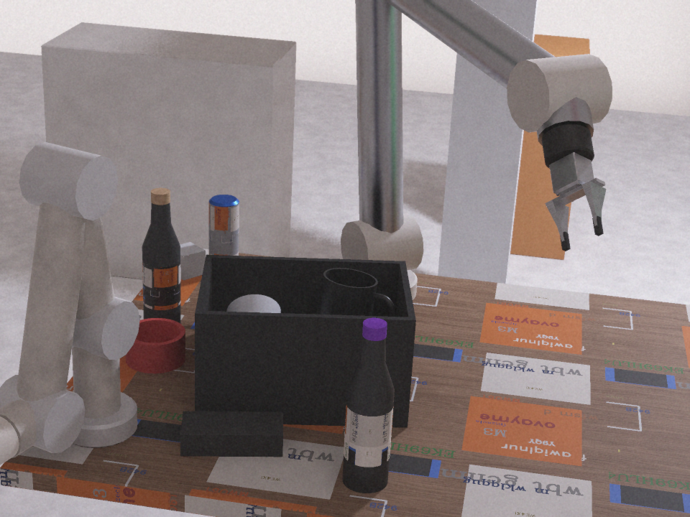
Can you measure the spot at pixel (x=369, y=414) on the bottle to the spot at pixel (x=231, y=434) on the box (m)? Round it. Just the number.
0.2
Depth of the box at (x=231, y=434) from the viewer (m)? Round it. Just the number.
1.6
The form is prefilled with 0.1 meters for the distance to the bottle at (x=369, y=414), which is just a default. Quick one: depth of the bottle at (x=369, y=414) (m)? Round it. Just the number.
1.5
